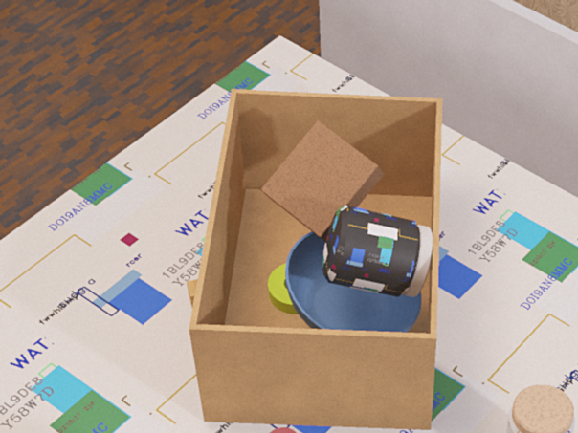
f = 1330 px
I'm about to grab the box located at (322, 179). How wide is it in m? 0.1
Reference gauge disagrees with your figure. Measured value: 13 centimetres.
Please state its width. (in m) 0.13
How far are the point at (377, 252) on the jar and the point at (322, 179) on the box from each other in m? 0.18
